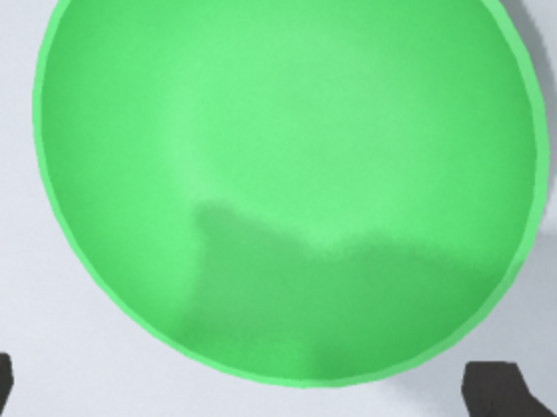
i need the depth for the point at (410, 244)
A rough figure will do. about 10 in
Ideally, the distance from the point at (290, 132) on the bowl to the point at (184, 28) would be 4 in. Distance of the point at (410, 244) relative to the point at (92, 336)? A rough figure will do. about 5 in
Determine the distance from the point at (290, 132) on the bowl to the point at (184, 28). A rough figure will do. about 2 in
